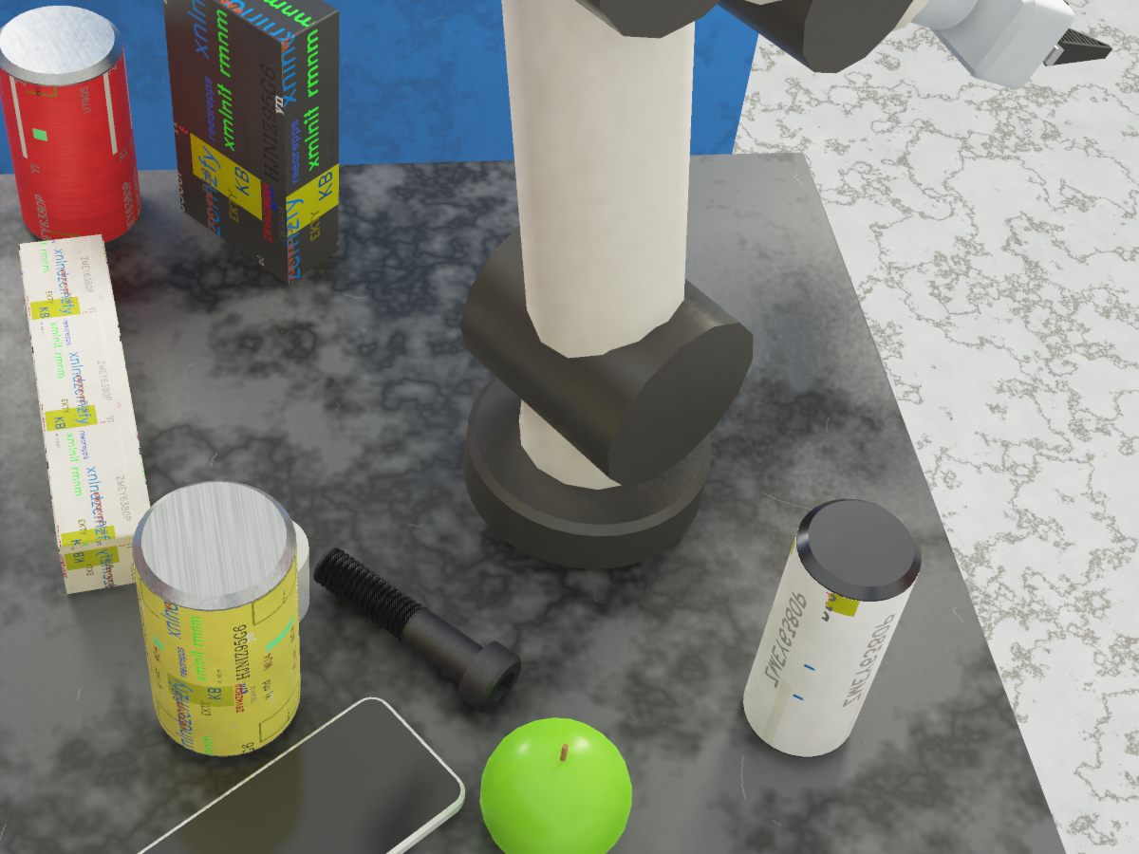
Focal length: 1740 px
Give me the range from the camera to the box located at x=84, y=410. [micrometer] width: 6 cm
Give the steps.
True size ≈ 6.0 cm (as stated)
Edges: (41, 419), (132, 407)
Size in the image = √((132 − 41)² + (419 − 407)²) = 92 px
Distance from the camera = focal length × true size / size in the image = 1740 × 6.0 / 92 = 113.5 cm
